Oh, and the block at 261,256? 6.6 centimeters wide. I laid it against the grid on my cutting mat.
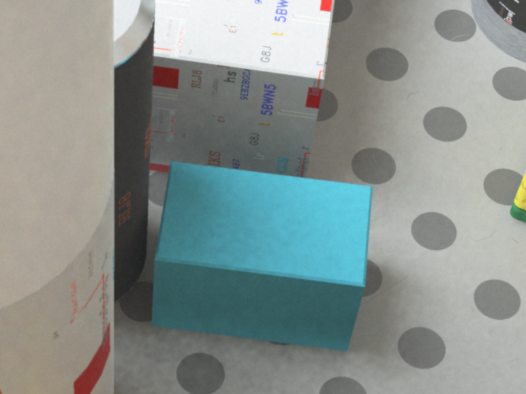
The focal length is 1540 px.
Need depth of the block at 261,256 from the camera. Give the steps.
True span = 6.6 cm (your figure)
Edges: (157, 243), (366, 269)
Span in the image = sqrt((366 - 157)**2 + (269 - 243)**2) = 211 px
Depth = focal length * true span / span in the image = 1540 * 6.6 / 211 = 48.2 cm
